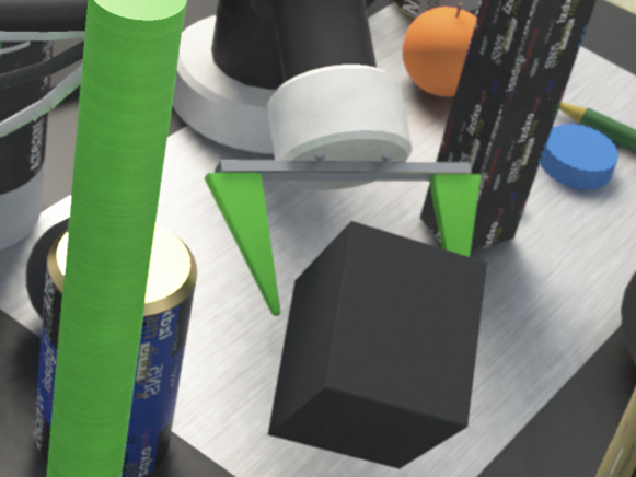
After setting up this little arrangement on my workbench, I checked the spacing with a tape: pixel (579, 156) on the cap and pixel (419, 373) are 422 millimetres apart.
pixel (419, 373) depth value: 737 millimetres
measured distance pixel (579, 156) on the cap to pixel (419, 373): 422 millimetres
